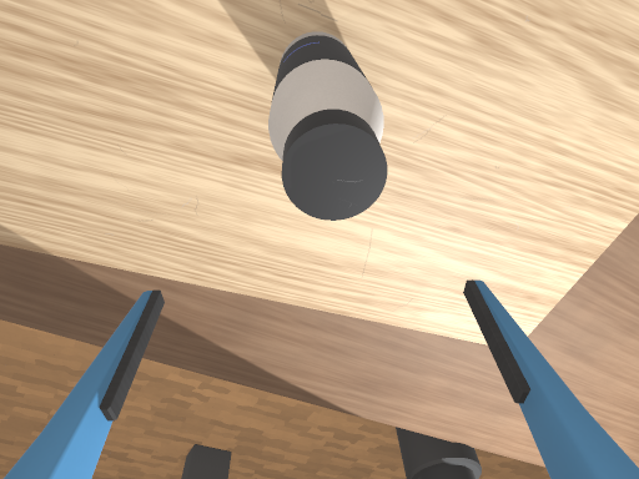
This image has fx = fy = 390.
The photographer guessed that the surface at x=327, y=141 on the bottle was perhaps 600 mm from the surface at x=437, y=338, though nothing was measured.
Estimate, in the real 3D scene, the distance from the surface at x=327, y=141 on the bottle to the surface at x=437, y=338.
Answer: 294 mm
